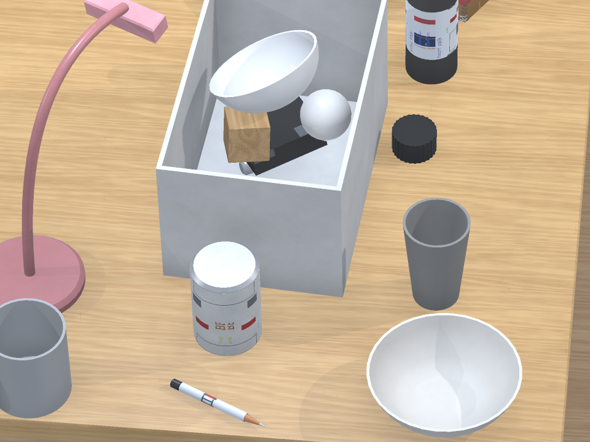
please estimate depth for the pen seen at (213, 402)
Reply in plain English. 3.88 m or so.
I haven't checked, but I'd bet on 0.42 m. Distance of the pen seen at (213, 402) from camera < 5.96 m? yep
